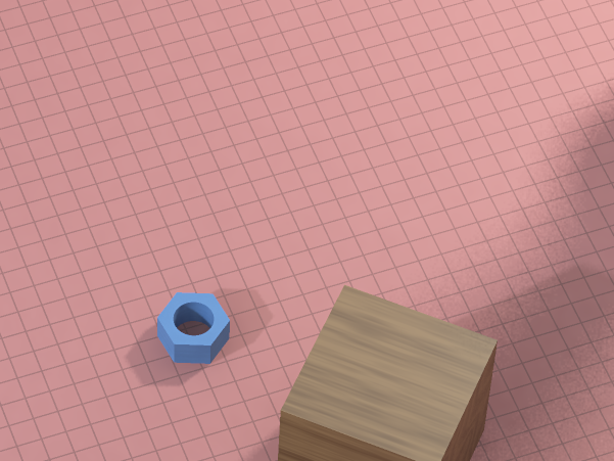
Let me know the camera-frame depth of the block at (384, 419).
~1.24 m
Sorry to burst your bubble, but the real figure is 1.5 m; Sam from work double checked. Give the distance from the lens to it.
1.5 m
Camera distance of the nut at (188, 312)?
~1.62 m
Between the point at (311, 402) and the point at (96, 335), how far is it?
~0.16 m
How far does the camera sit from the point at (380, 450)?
~1.49 m
